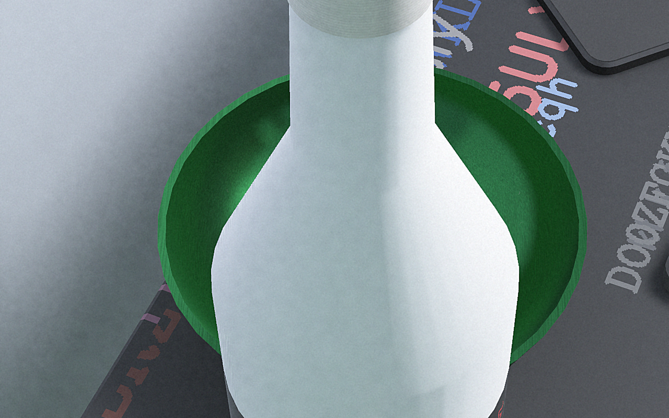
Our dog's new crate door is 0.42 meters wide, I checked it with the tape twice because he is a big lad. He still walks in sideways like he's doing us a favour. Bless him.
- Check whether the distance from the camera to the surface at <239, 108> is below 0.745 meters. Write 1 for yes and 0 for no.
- 1
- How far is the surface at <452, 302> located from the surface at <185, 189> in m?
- 0.253 meters.
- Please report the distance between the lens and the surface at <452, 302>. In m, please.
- 0.361 meters.
